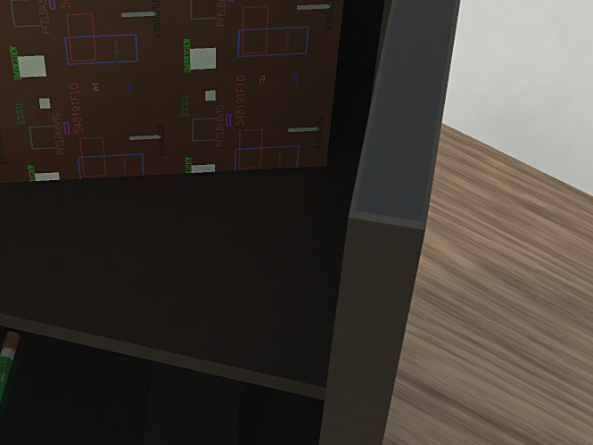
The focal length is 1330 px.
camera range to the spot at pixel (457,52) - 79.5 inches
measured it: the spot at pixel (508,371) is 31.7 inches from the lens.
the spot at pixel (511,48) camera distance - 79.8 inches
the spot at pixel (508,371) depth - 31.7 inches
